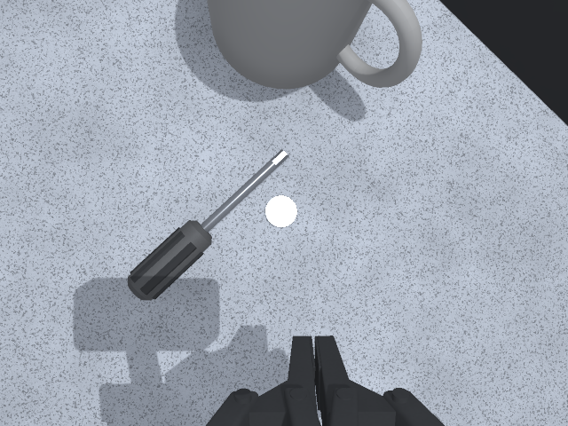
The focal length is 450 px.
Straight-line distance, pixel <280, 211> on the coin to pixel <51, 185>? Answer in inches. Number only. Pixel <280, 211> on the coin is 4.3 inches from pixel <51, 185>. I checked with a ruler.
4.3

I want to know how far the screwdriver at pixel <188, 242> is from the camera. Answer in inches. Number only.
7.8

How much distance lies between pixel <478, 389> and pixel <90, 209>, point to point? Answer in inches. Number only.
8.2

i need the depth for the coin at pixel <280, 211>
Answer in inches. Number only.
8.5

